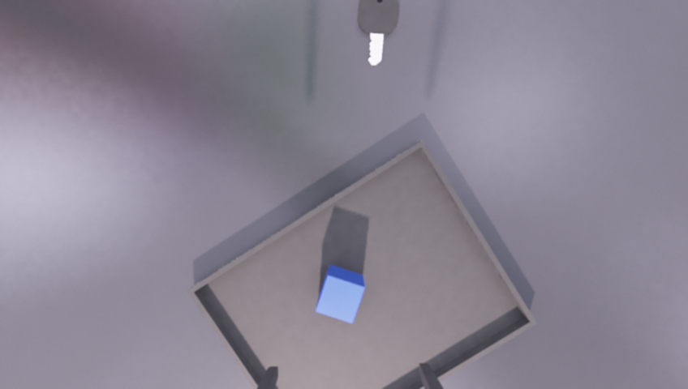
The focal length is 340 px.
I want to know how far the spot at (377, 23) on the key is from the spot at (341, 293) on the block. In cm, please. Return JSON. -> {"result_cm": 17.8}
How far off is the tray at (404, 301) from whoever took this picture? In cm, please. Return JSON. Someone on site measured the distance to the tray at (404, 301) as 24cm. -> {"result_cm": 24}
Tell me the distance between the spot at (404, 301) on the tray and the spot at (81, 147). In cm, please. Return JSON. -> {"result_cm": 25.3}
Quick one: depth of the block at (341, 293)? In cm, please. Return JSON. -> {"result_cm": 21.4}
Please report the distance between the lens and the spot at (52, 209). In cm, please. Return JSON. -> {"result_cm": 24}
